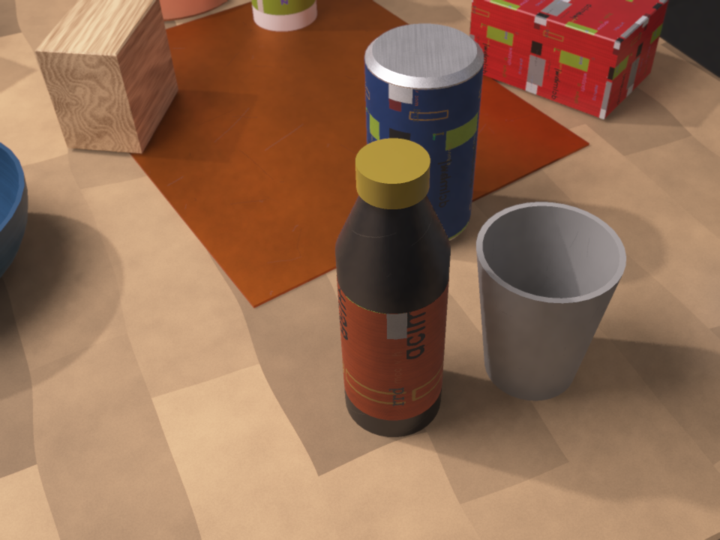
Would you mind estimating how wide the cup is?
64 millimeters.

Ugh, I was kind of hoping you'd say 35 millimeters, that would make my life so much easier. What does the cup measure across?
64 millimeters.

